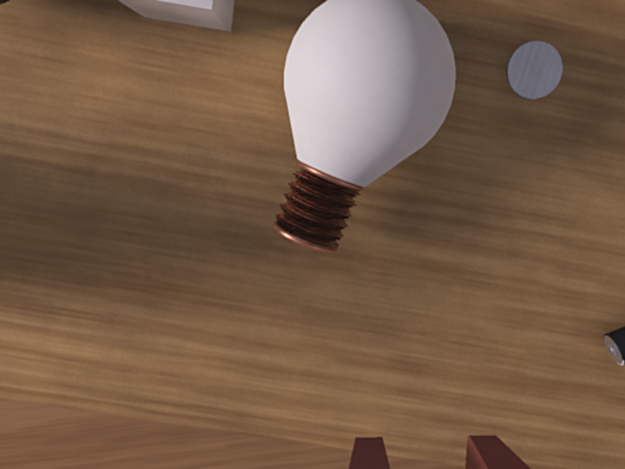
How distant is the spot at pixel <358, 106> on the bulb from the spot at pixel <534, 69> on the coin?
9.3 centimeters.
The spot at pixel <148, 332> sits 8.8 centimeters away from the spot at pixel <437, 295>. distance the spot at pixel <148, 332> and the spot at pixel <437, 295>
8.8 centimeters.
